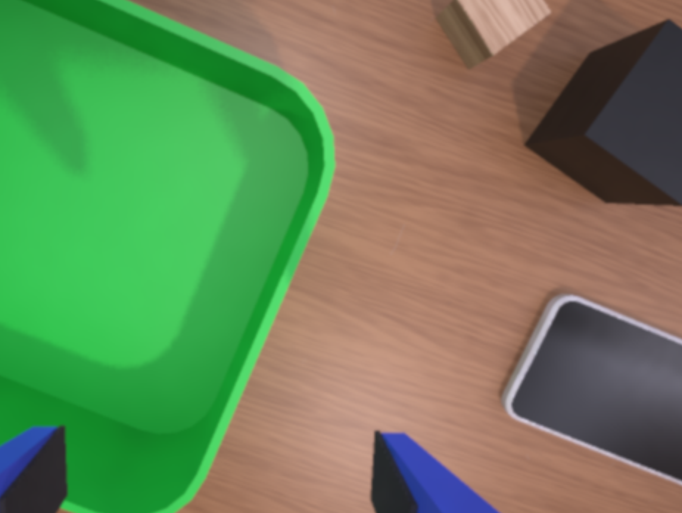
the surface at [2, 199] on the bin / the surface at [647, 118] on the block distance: 279 millimeters
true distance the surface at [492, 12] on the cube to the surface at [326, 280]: 135 millimeters
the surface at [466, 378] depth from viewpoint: 287 millimeters
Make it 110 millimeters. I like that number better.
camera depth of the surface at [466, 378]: 287 millimeters
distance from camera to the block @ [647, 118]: 229 millimeters
